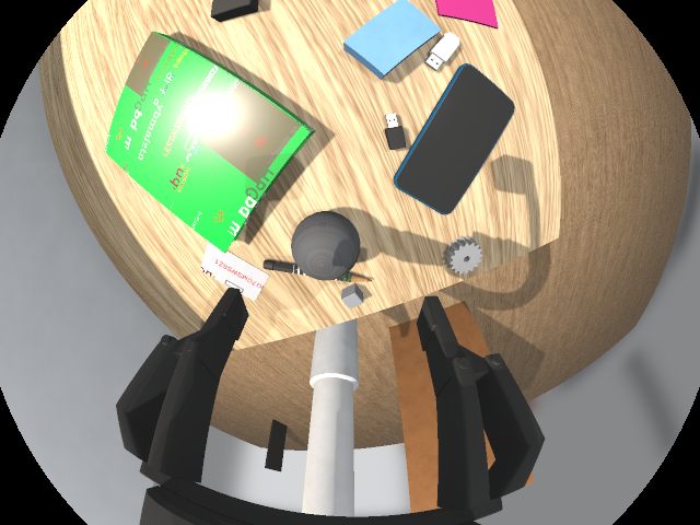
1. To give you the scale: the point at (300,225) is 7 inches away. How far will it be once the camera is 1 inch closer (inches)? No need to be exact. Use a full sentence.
That comes to 6 inches.
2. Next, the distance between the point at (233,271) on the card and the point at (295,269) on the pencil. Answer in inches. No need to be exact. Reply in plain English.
Straight-line distance, the point at (233,271) on the card to the point at (295,269) on the pencil: 3 inches.
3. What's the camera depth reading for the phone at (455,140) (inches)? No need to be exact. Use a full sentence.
Measured from the camera, the phone at (455,140) is 6 inches away.
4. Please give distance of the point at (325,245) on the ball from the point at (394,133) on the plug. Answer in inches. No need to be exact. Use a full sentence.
Measured point to point, the point at (325,245) on the ball and the point at (394,133) on the plug are 4 inches apart.
